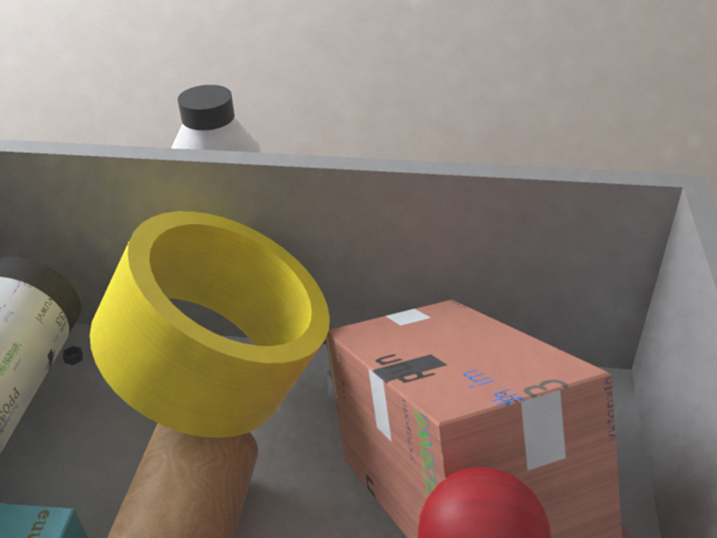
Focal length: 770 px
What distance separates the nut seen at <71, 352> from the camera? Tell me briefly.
435 mm, roughly.
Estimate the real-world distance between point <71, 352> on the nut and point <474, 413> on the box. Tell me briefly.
About 273 mm, straight-line.
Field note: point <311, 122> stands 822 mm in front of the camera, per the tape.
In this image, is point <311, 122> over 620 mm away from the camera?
Yep.
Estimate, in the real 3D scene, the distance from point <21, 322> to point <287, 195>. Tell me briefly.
It comes to 135 mm.
